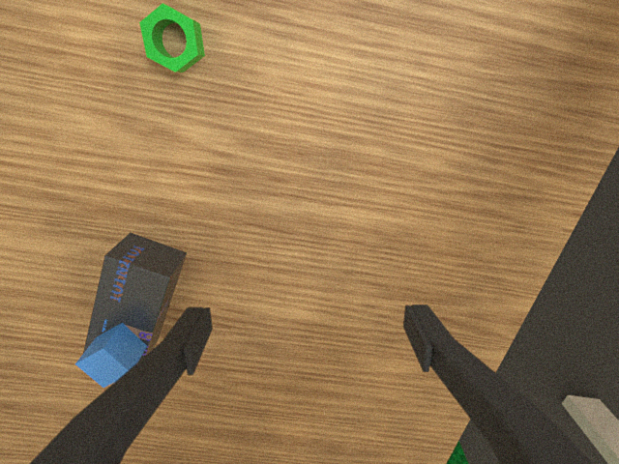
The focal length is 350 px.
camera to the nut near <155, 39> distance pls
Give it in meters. 0.22 meters
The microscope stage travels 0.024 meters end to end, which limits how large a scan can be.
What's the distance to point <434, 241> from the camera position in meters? 0.29 meters
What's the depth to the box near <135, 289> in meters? 0.26 meters
